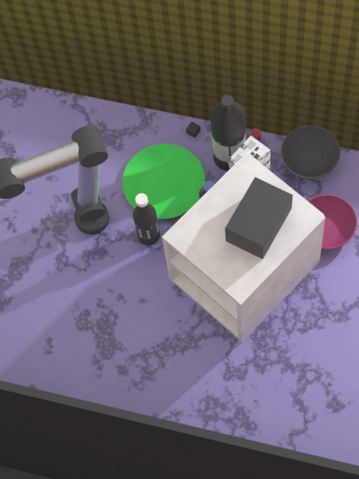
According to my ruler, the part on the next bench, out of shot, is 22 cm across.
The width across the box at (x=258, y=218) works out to 11 cm.
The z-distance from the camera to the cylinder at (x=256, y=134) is 334 cm.
